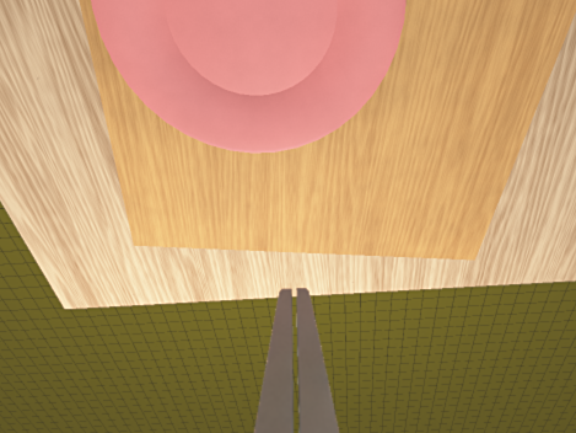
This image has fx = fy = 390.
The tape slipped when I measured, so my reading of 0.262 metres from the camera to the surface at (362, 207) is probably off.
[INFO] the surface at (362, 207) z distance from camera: 0.37 metres
